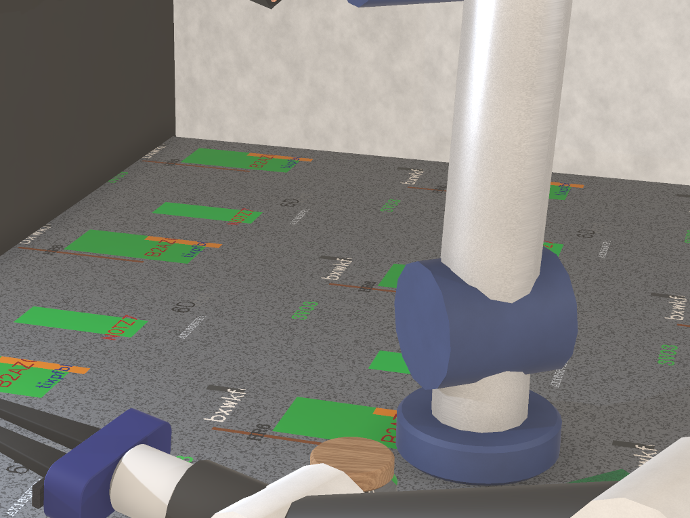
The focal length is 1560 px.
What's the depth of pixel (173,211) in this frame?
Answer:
1.9 metres
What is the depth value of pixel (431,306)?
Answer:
1.23 metres
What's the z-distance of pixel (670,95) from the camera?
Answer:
3.69 metres
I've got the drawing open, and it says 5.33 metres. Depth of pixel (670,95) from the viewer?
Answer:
5.33 metres
